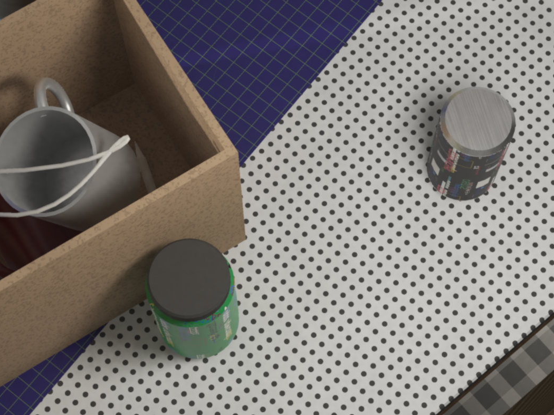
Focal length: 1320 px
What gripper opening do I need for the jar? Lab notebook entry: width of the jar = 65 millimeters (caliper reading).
65 millimeters
